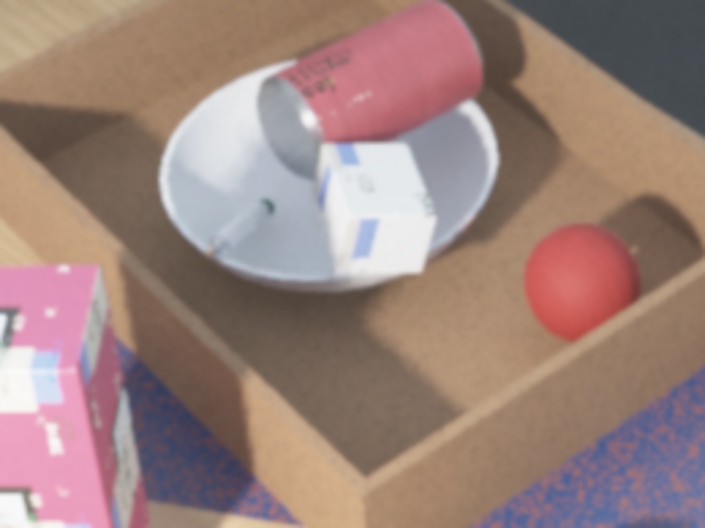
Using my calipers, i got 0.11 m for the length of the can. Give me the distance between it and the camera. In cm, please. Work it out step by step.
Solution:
Physical size = 11.0 cm (as stated)
Endpoints: (266, 140), (471, 37)
Size in pixels = √((471 − 266)² + (140 − 37)²) = 229 px
Focal length ≈ 2260 px
Distance from the camera = focal length × physical size / size in pixels = 2260 × 11.0 / 229 = 108.6 cm
